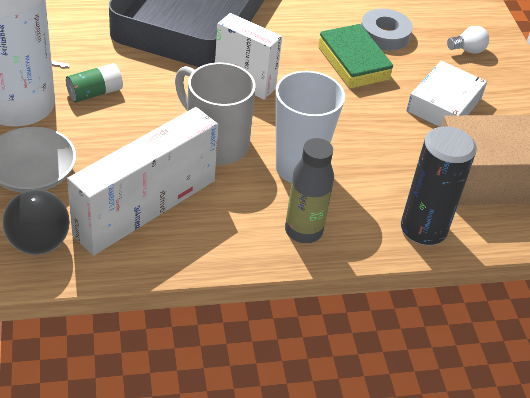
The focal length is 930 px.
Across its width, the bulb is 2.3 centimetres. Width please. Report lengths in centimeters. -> 2.3 cm
